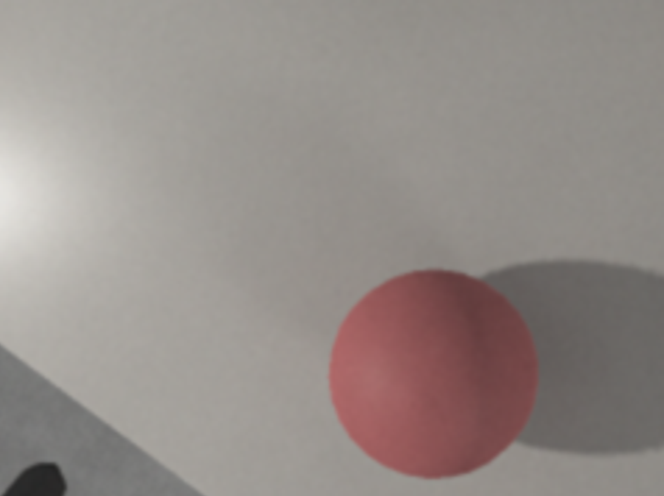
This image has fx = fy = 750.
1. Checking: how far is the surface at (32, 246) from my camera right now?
23.8 centimeters
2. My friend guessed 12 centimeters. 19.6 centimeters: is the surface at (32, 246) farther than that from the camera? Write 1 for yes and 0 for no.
1
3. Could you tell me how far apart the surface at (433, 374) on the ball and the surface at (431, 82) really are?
8.2 centimeters
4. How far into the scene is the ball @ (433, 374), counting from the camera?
15.6 centimeters
